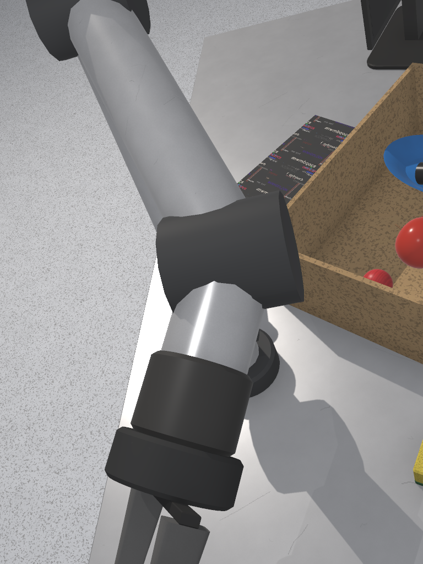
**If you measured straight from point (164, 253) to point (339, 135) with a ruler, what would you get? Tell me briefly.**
Roughly 72.2 cm in a straight line.

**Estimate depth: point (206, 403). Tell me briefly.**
It's 33.9 cm away.

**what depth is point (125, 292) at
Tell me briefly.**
Estimated at 197.4 cm.

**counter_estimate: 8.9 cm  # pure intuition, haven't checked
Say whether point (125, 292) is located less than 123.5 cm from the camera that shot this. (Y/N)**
N

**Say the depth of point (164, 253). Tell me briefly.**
It's 36.7 cm away.

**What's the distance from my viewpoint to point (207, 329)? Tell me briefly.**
It's about 35.3 cm away.

